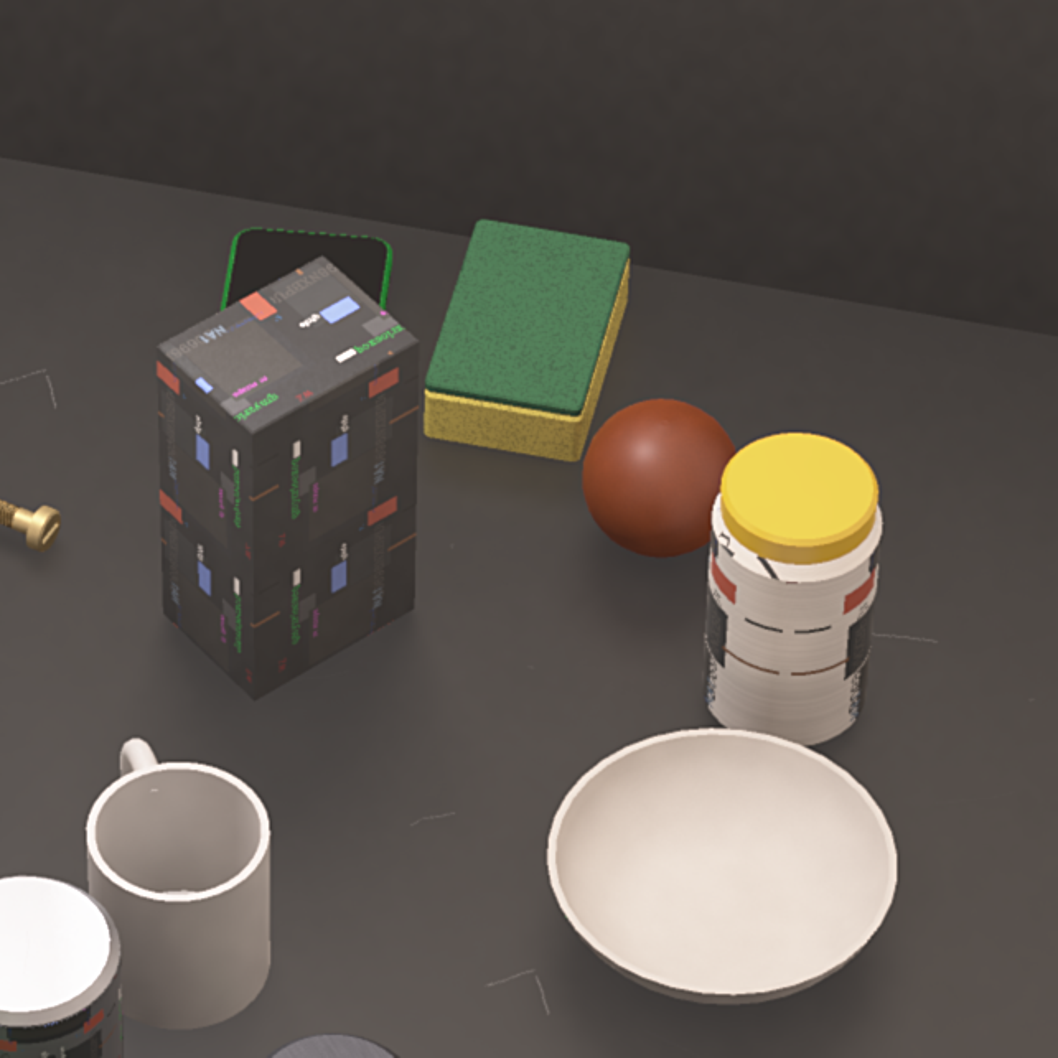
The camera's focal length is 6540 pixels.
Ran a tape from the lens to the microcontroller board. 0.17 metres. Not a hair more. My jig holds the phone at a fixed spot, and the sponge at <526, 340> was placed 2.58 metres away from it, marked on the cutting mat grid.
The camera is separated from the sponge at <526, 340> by 2.58 metres.
